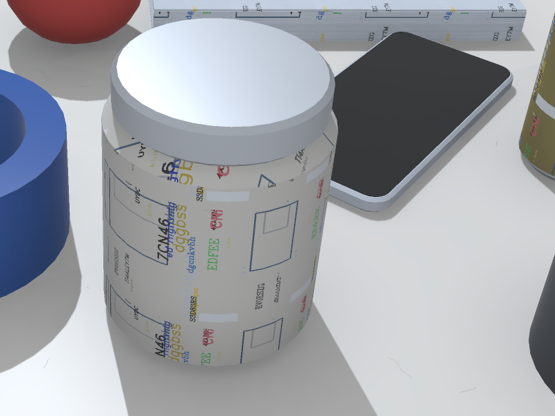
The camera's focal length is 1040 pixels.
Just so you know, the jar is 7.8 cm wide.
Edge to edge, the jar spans 7.8 cm.
